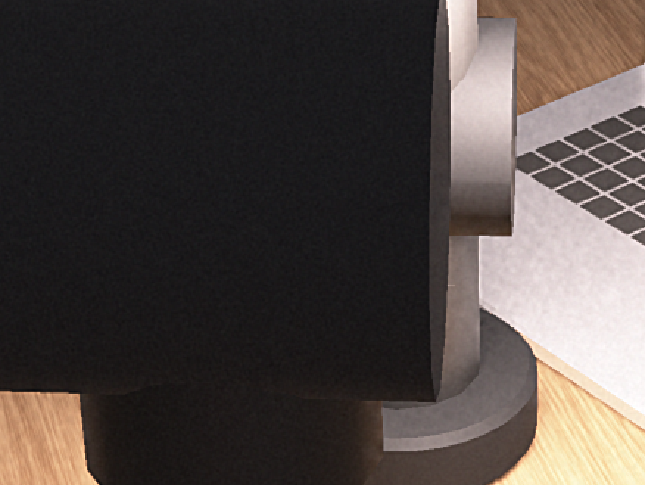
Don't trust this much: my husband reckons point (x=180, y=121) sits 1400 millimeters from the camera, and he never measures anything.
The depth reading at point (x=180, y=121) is 593 millimeters.
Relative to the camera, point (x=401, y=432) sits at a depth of 1218 millimeters.
